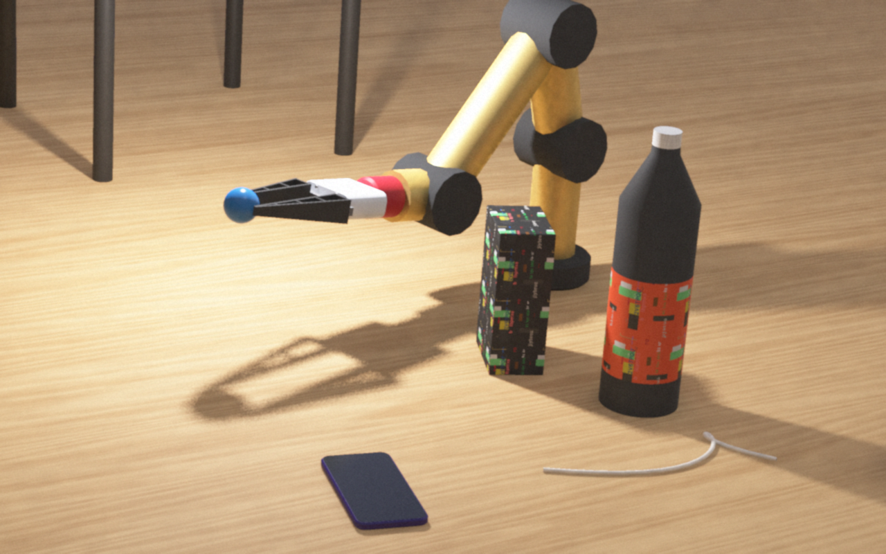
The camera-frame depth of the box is 2.3 m.
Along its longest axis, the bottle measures 0.3 m.
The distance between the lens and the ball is 2.2 m.
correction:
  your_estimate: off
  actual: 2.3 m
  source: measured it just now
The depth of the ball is 2.3 m.
